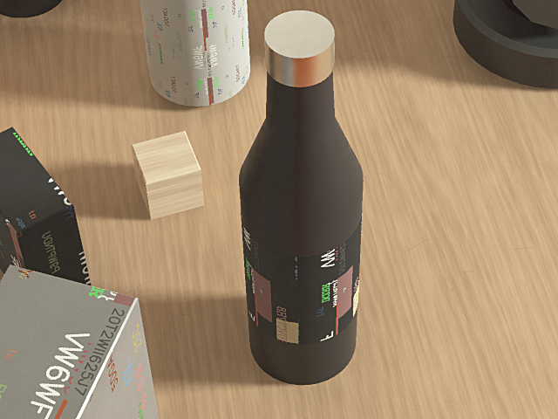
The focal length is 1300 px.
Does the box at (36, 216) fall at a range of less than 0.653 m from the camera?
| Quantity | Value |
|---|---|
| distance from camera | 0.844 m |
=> No
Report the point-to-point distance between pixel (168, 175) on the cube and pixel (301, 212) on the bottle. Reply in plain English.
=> Straight-line distance, pixel (168, 175) on the cube to pixel (301, 212) on the bottle: 0.228 m.
